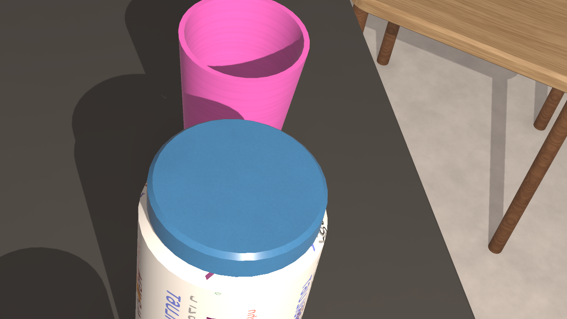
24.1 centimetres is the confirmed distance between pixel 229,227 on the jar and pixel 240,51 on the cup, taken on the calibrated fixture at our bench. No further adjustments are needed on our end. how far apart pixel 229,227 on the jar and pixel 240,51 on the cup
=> 24.1 centimetres
